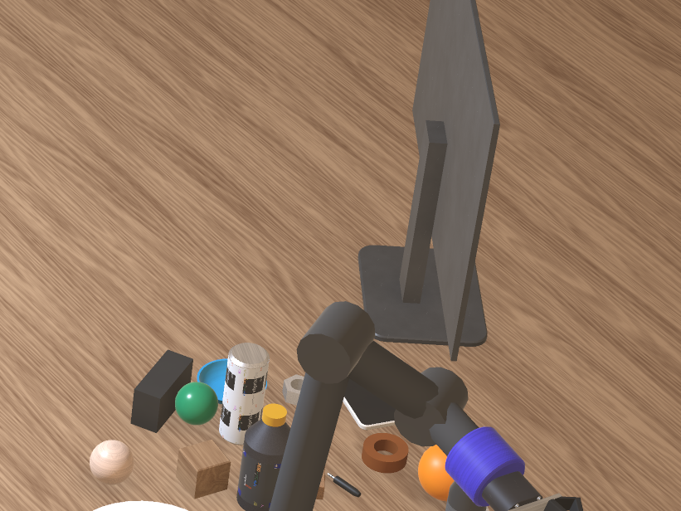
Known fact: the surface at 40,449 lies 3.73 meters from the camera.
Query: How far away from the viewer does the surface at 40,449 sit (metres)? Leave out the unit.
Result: 3.73
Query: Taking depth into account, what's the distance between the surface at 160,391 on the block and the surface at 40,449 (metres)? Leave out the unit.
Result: 0.17
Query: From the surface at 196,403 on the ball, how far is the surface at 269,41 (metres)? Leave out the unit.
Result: 1
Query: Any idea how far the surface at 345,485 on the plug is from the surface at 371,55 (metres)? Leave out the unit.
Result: 1.08
